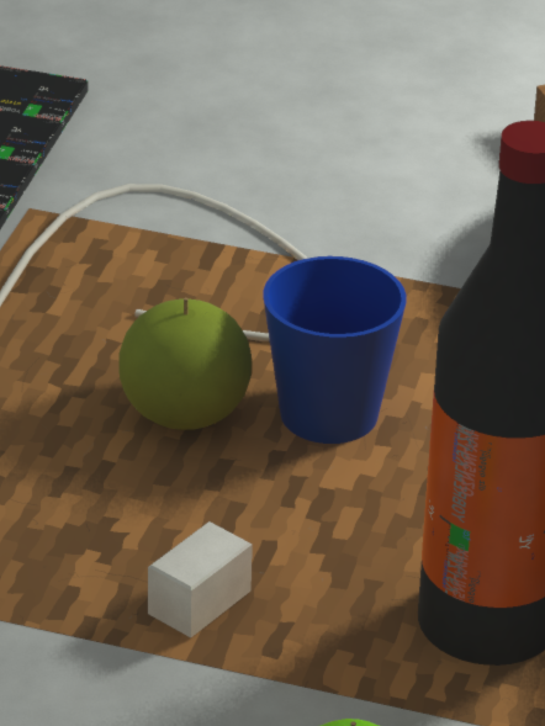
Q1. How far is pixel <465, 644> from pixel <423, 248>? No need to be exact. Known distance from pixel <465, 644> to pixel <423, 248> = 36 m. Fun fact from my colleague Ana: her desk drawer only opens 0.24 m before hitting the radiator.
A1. It looks closer to 0.4 m, so I'd double-check that 36 m.

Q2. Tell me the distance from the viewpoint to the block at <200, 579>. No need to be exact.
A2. 1.5 m

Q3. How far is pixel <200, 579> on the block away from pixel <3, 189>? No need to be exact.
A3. 0.4 m

